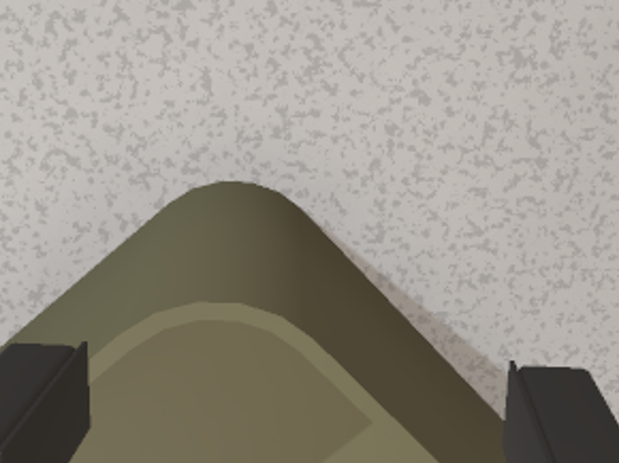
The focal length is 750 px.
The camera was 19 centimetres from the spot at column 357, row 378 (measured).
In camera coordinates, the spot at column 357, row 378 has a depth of 19 centimetres.
